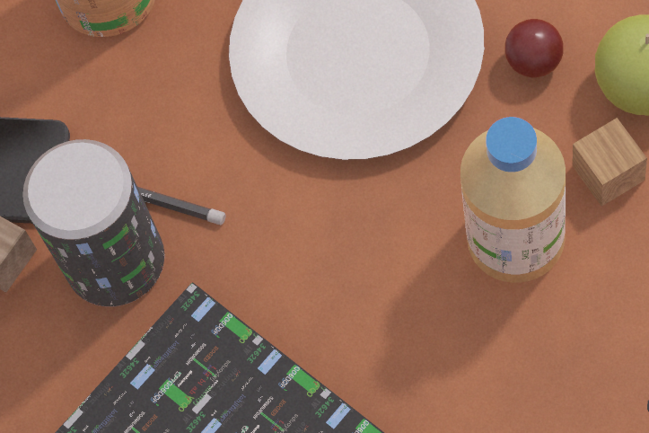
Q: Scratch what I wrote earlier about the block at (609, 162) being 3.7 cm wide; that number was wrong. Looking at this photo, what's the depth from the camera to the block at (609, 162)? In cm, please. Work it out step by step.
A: True size ≈ 4.3 cm
Edges: (582, 178), (636, 145)
Size in the image = √((636 − 582)² + (178 − 145)²) = 63 px
Focal length ≈ 1980 px
Depth = focal length × true size / size in the image = 1980 × 4.3 / 63 = 135.1 cm
